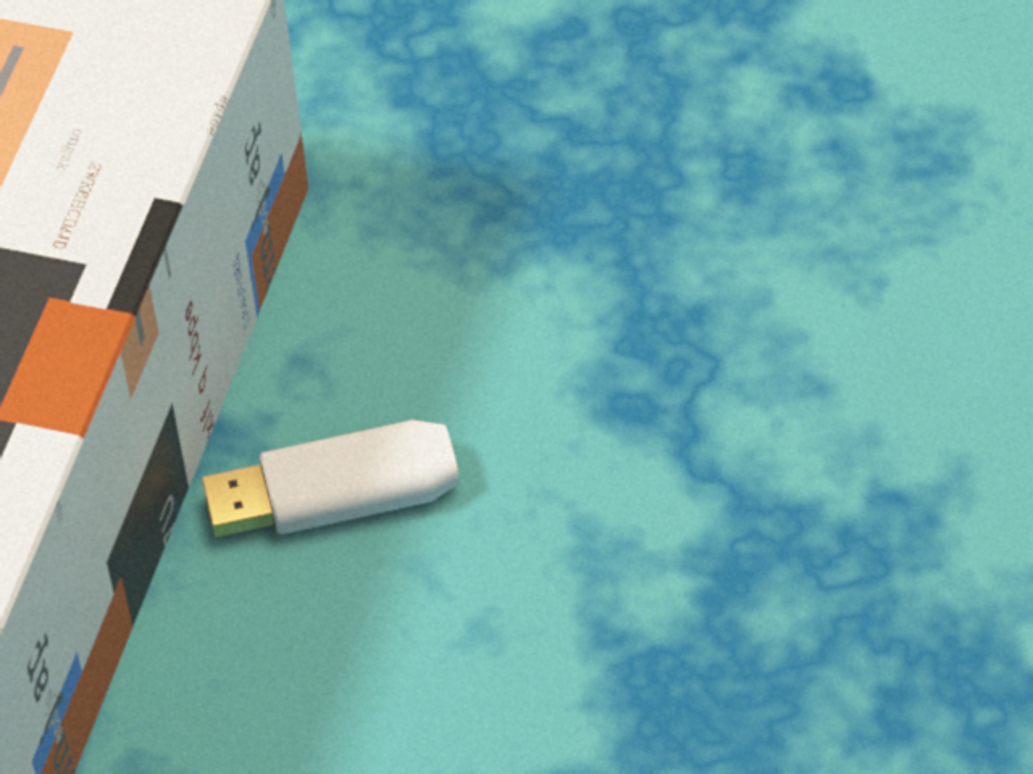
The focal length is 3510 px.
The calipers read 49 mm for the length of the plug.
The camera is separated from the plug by 691 mm.
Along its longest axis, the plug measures 49 mm.
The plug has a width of 17 mm.
